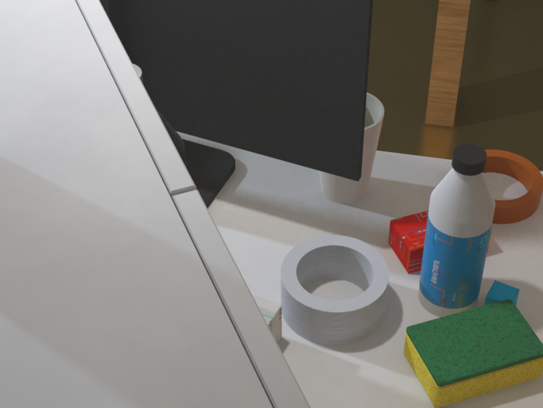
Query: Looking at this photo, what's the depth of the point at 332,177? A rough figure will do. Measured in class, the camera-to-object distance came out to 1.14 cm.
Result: I think there's been a mix-up: it looks like 1.14 metres, not 1.14 cm.
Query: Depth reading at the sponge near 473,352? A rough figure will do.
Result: I'd estimate 0.96 metres.
